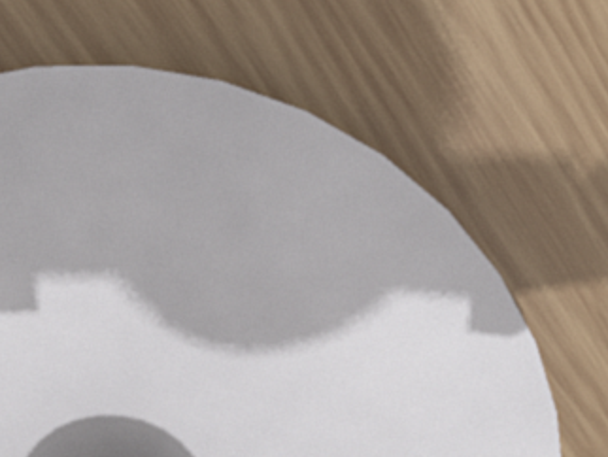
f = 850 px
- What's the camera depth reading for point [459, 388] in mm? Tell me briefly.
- Depth: 240 mm.
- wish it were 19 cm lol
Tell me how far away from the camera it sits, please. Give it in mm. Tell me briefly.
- About 240 mm.
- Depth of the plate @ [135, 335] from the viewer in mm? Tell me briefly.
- About 239 mm from the camera.
